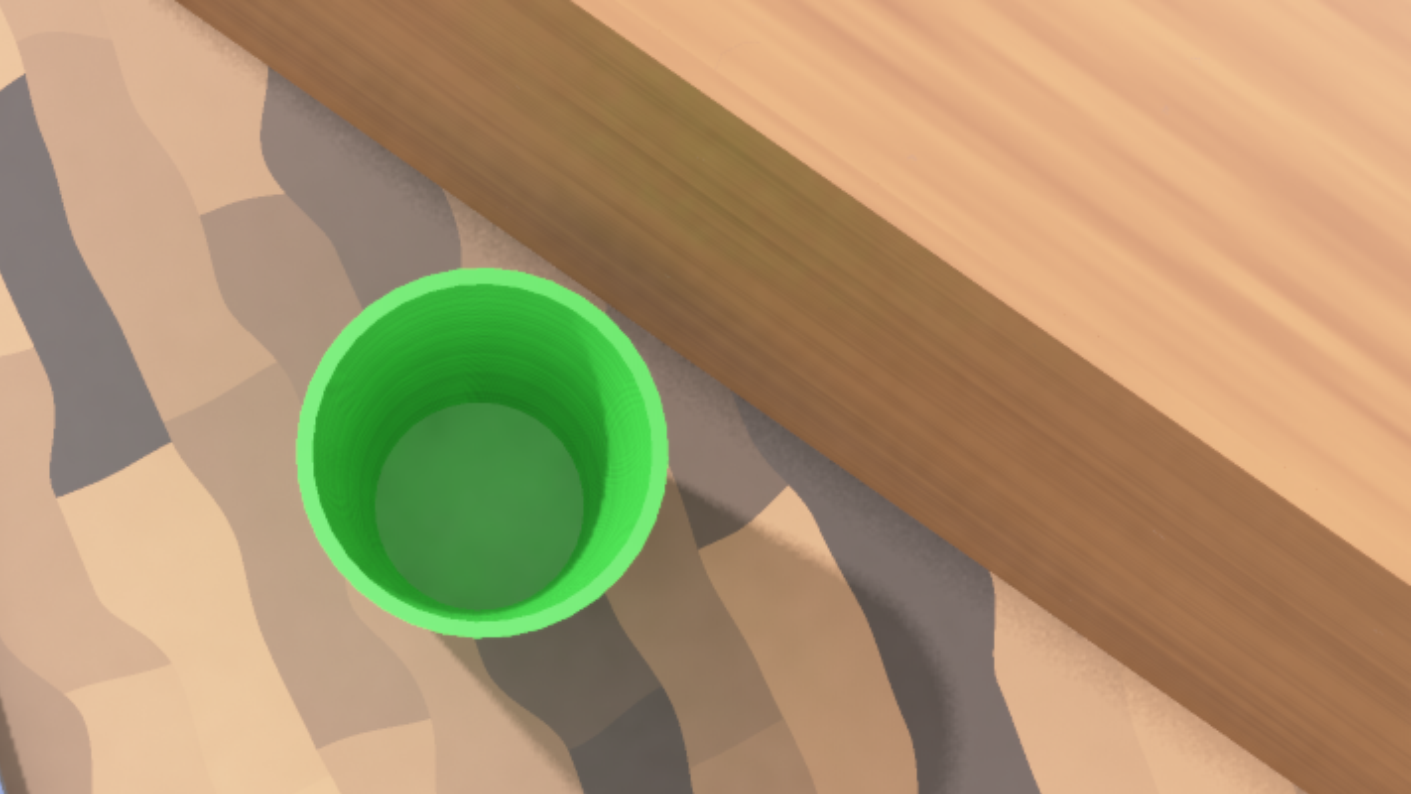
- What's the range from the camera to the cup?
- About 113.1 centimetres from the camera.
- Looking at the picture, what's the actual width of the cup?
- The cup: about 6.9 centimetres.
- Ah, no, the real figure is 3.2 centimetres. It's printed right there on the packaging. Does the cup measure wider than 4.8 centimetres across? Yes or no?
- no
